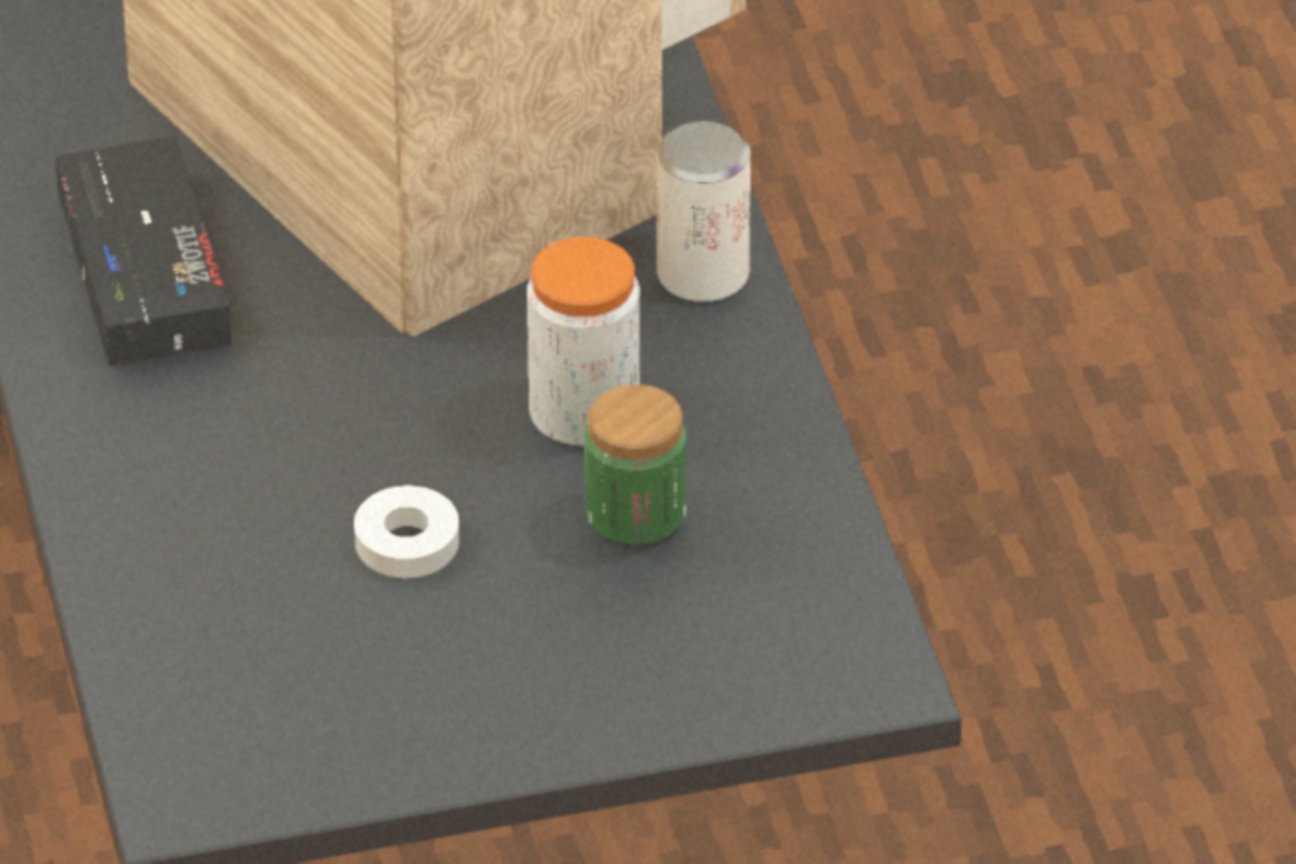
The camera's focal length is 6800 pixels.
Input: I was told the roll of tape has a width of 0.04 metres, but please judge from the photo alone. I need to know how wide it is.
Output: 0.07 metres
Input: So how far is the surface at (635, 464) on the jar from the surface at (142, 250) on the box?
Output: Close to 0.45 metres.
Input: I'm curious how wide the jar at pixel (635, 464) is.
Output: Maybe 0.07 metres.
